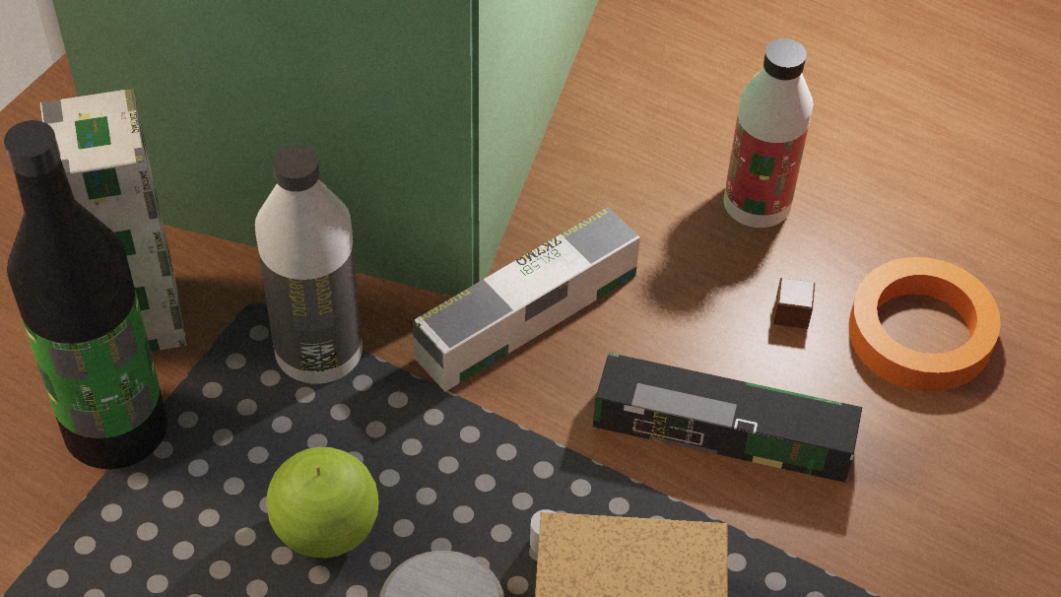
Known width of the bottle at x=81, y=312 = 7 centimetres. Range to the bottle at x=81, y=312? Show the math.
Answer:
Actual size = 7.0 cm (as stated)
Edges: (19, 312), (131, 275)
Apparent size = √((131 − 19)² + (312 − 275)²) = 118 px
Focal length ≈ 1800 px
Depth = focal length × actual size / apparent size = 1800 × 7.0 / 118 = 106.8 cm
